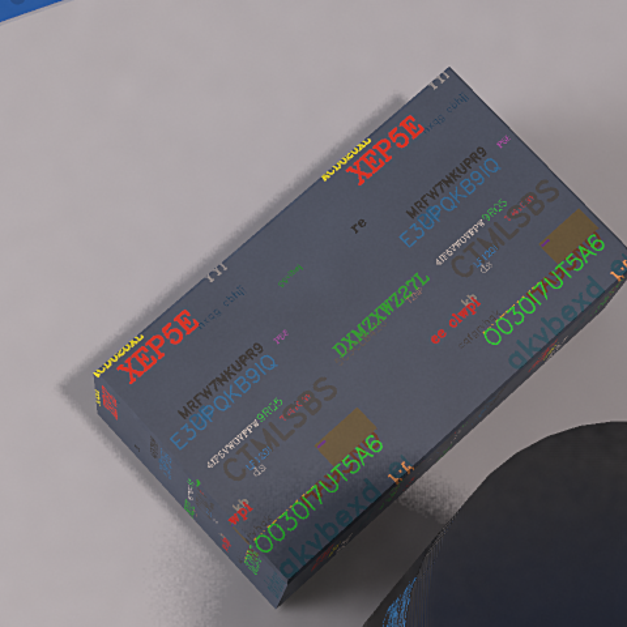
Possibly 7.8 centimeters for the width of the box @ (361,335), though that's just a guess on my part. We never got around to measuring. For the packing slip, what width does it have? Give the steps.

Distance from the camera ≈ 54.6 cm
Endpoints: (265, 224), (460, 437)
Size in pixels = √((460 - 265)² + (437 - 224)²) = 289 px
Focal length ≈ 2120 px
Actual size = distance from the camera × size in pixels / focal length = 54.6 × 289 / 2120 = 7.4 cm
